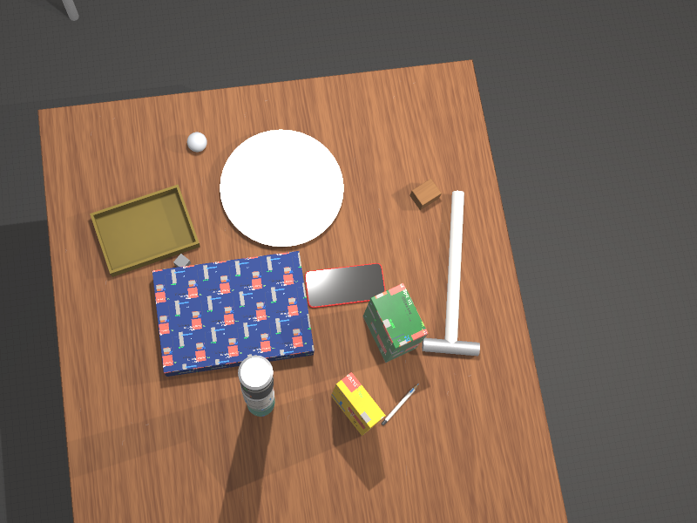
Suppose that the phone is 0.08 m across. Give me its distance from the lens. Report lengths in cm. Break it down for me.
Physical span = 8.0 cm (given)
Endpoints: (343, 266), (347, 304)
Span in pixels = sqrt((347 - 343)**2 + (304 - 266)**2) = 38 px
Focal length ~ 970 px
Depth = focal length * physical span / span in pixels = 970 * 8.0 / 38 = 204.2 cm
